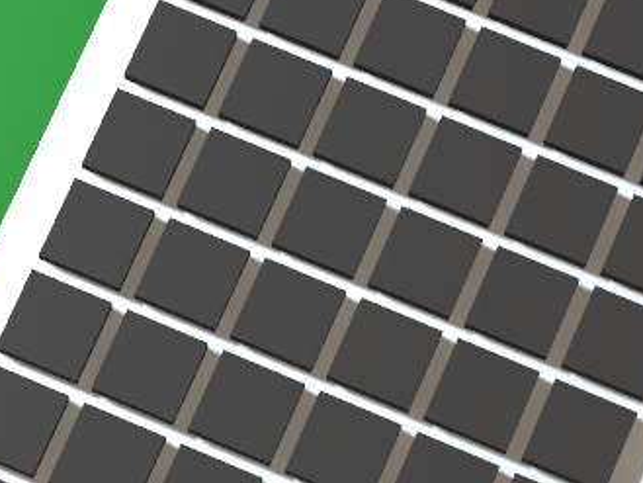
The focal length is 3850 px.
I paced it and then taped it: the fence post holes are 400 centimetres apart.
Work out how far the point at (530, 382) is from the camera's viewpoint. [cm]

Approx. 69.5 centimetres

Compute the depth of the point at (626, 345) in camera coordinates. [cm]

Approx. 69.7 centimetres

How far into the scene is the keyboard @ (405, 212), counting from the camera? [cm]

Approx. 70.3 centimetres

